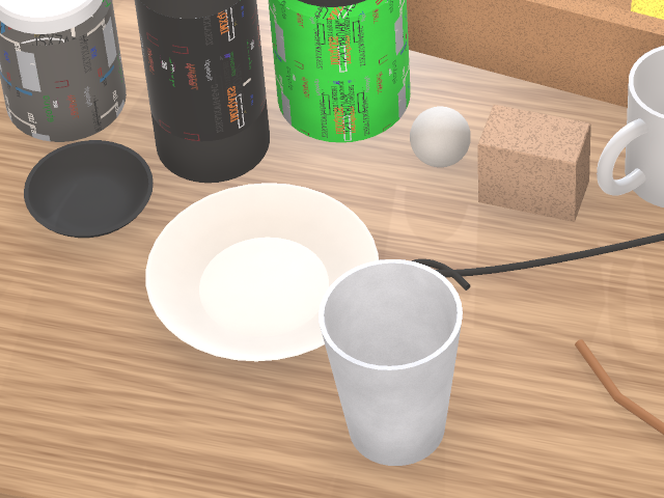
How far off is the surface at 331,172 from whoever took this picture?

About 1.82 m.

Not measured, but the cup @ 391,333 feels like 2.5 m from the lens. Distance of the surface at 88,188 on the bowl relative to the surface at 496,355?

About 0.3 m.

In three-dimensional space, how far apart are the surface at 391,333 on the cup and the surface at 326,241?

About 0.13 m.

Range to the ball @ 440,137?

About 1.79 m.

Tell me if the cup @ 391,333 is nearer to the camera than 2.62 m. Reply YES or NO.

YES.

